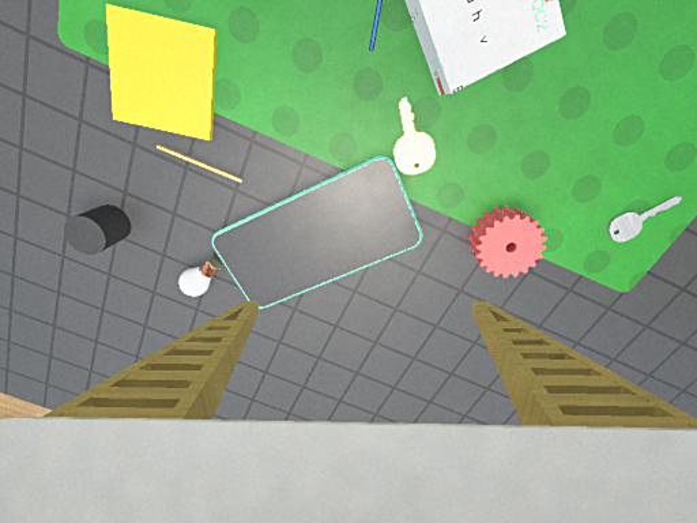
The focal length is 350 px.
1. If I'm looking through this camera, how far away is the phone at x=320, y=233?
Somewhere near 27cm.
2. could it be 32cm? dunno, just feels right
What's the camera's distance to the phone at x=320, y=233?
The phone at x=320, y=233 sits about 27cm away.
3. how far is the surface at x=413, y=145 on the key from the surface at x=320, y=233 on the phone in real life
I'd say 9cm.
